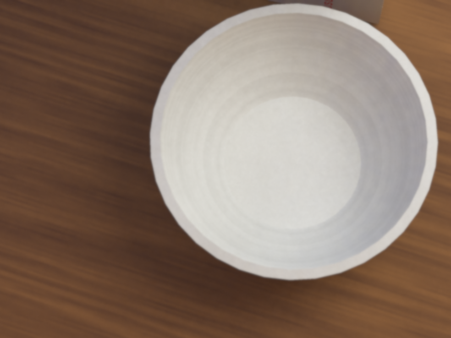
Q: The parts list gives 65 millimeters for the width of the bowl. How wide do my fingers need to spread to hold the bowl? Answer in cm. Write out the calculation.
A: Physical span = 6.5 cm (your figure)
No estimate is needed, so the answer is 6.5 cm.
